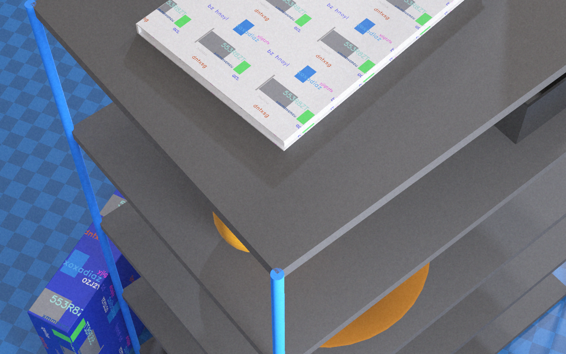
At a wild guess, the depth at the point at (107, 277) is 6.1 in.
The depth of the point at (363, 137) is 26.3 in.
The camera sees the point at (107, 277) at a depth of 43.3 in.
